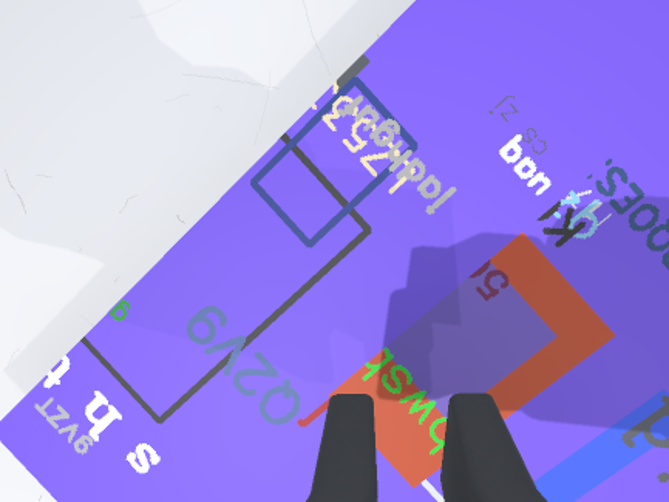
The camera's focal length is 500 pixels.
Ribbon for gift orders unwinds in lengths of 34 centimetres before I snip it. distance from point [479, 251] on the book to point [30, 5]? 13.5 centimetres
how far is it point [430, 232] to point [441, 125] 2.3 centimetres
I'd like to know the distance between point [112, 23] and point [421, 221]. 9.8 centimetres
